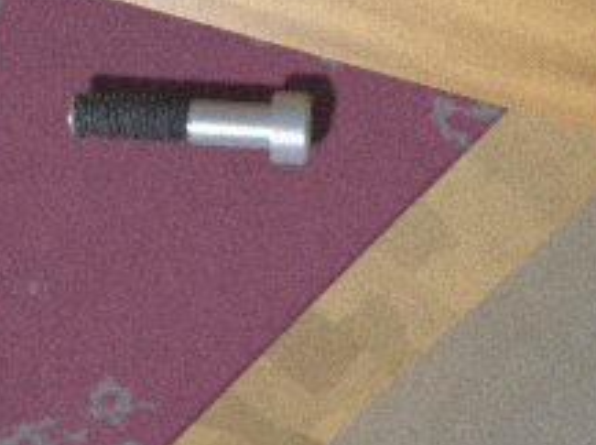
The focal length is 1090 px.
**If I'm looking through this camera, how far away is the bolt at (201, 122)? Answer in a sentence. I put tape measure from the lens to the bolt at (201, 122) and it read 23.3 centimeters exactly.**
Along the camera's viewing axis, the bolt at (201, 122) is 23.3 centimeters out.

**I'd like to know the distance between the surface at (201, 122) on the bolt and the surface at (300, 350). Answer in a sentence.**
Between the surface at (201, 122) on the bolt and the surface at (300, 350), the distance is 89.8 centimeters.

